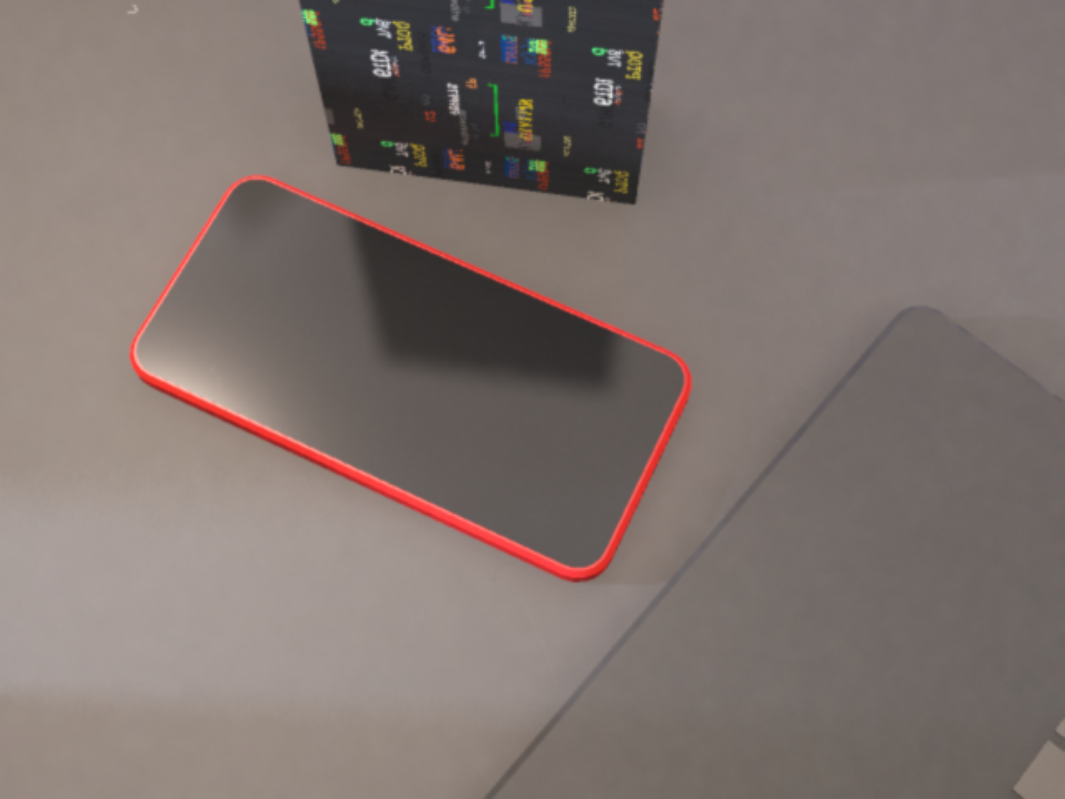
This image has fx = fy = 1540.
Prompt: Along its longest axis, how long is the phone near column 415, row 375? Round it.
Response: Approx. 0.15 m.

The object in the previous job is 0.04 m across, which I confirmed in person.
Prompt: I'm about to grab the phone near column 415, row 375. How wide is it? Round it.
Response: Approx. 0.07 m.

